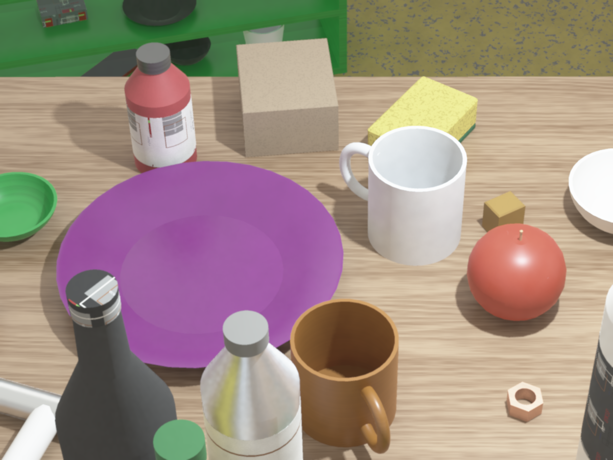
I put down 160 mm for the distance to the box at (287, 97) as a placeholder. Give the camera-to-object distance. 1310 mm.
